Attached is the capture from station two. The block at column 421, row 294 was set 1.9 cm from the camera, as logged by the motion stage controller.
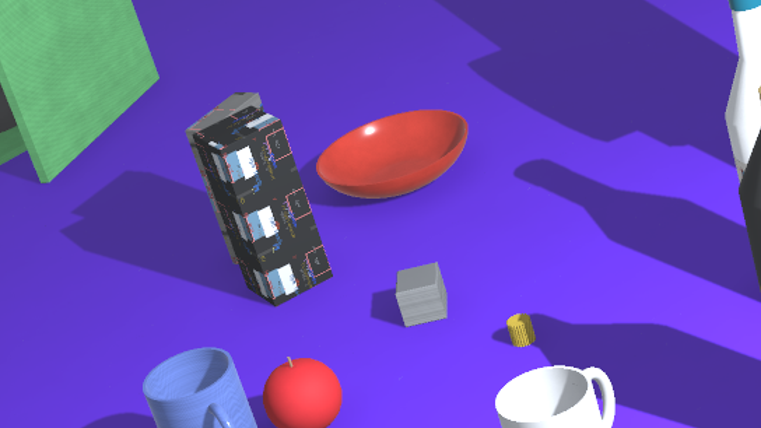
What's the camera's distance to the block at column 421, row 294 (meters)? 1.9 cm can't be right. It looks like about 1.86 meters.
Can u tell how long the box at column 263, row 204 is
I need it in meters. Roughly 0.2 meters
